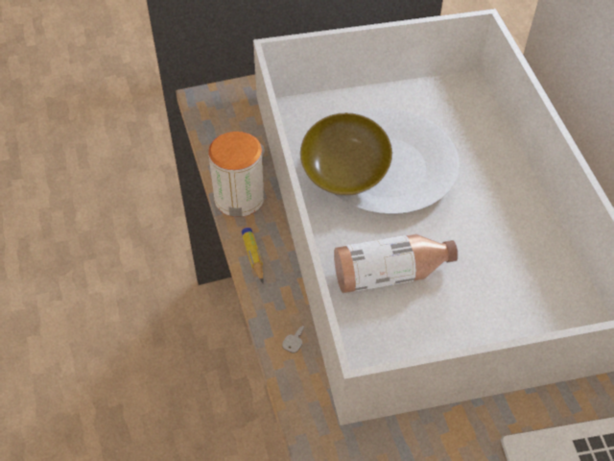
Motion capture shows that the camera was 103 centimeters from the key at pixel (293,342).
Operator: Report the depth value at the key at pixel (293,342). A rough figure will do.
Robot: The depth is 103 centimeters.
